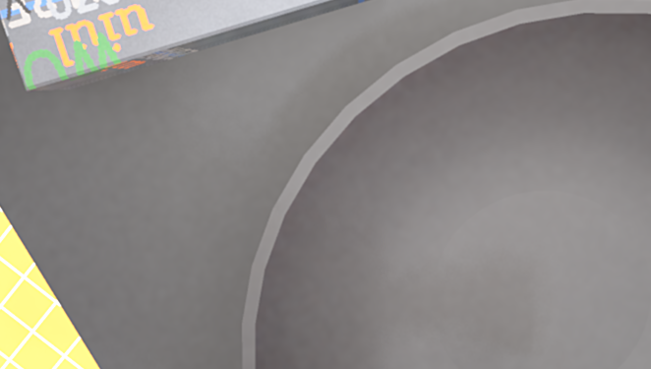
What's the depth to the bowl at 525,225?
18.8 cm
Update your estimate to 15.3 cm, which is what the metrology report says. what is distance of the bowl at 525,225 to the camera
15.3 cm
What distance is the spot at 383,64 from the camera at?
15.2 cm
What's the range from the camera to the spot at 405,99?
13 cm
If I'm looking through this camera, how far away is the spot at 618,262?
15.3 cm
